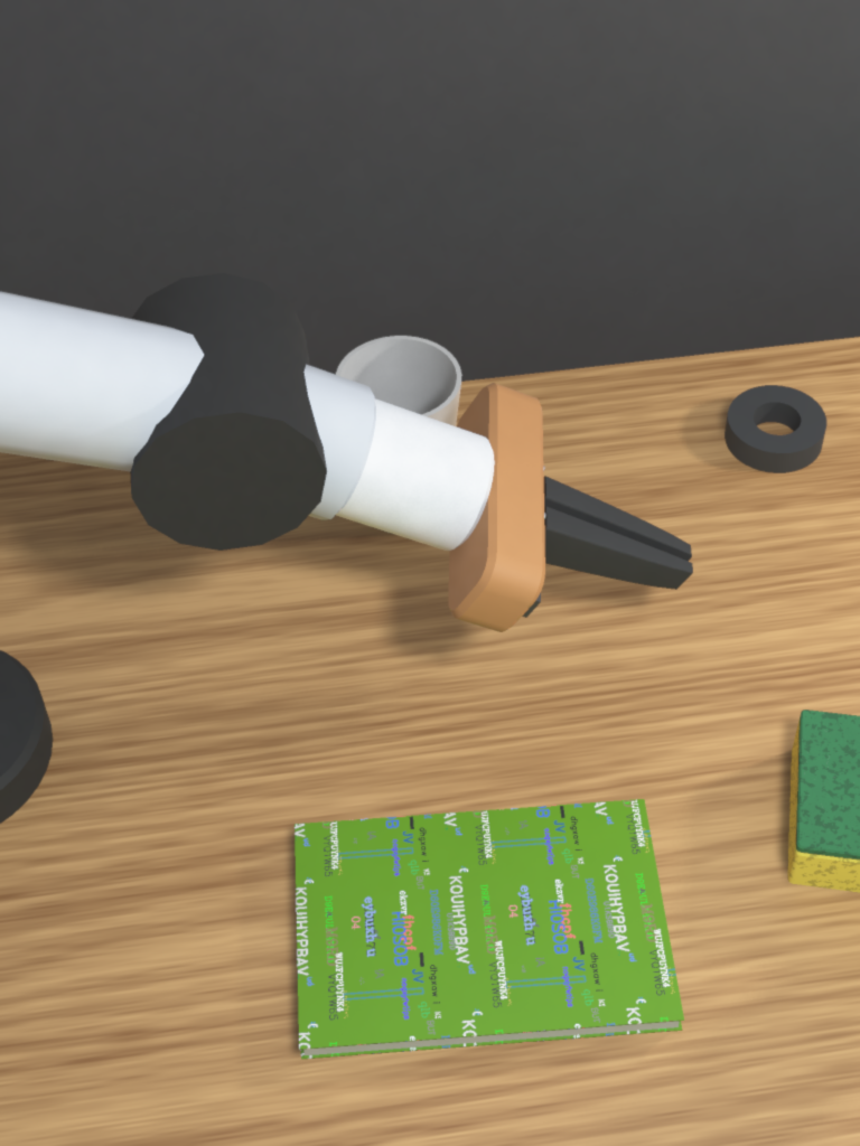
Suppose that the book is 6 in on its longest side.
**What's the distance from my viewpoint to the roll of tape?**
34 in

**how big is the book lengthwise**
6 in

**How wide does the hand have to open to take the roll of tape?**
2 in

